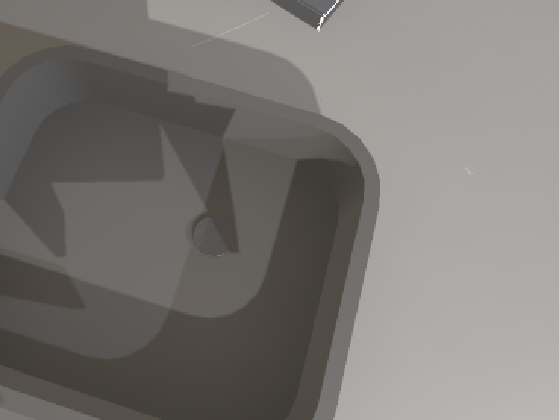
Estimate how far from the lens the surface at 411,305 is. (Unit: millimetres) 198
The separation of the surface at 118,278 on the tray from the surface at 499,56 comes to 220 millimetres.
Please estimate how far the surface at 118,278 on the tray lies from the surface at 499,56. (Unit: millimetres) 220
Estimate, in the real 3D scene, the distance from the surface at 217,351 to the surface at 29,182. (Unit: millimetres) 111
